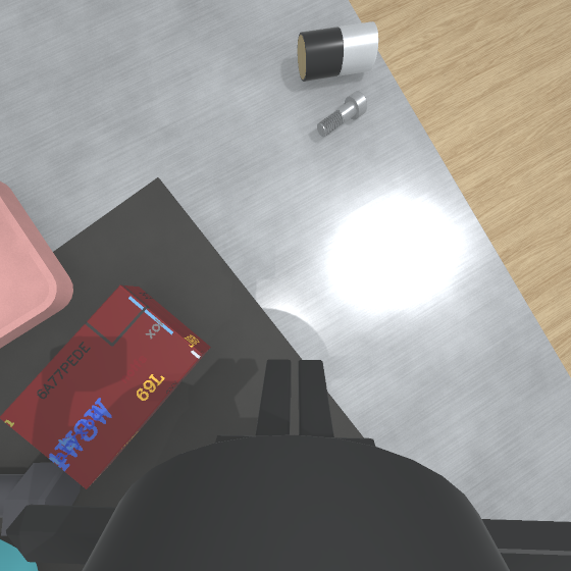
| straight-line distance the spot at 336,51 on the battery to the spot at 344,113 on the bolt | 3.7 centimeters |
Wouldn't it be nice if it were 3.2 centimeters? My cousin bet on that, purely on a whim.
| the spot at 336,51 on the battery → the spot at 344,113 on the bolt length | 3.7 centimeters |
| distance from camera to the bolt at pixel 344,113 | 18 centimeters |
